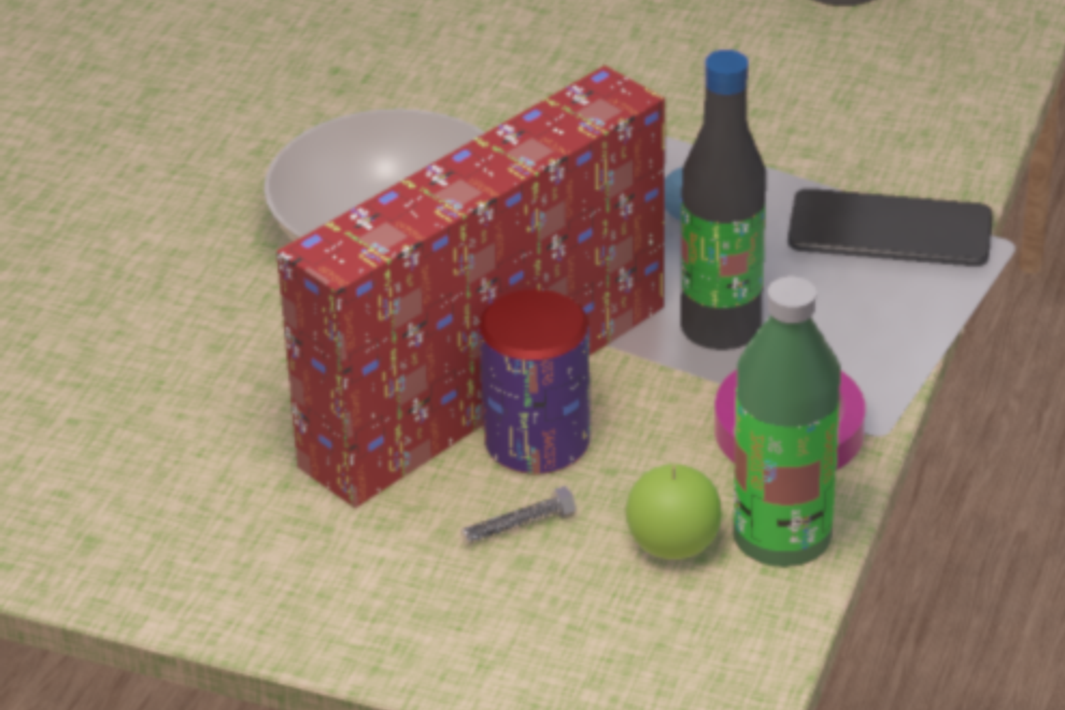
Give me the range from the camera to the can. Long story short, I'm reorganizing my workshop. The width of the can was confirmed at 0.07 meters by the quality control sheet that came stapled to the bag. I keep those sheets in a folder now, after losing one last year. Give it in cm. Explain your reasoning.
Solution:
Real size: about 7.0 cm (from the question)
Endpoints: (483, 383), (588, 380)
Size in the image = sqrt((588 - 483)^2 + (383 - 380)^2) = 105 px
Focal length: about 2820 px
Distance = focal length * real size / size in the image = 2820 * 7.0 / 105 = 188.0 cm
